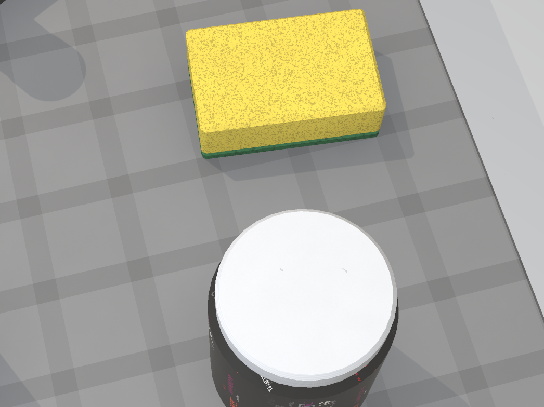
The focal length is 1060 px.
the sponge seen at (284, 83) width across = 2.9 inches
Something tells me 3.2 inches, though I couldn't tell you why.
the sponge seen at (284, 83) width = 2.9 inches
